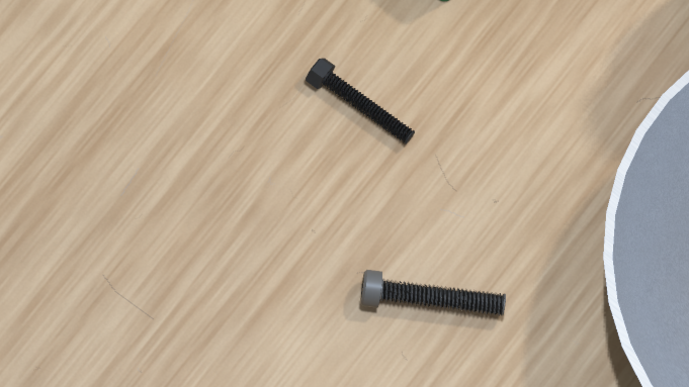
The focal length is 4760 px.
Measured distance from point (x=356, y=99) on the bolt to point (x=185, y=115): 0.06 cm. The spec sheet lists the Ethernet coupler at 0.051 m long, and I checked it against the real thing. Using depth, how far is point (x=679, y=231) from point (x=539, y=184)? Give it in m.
0.05 m.
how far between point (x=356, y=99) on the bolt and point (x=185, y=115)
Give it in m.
0.06 cm can't be right. It looks like about 0.06 m.
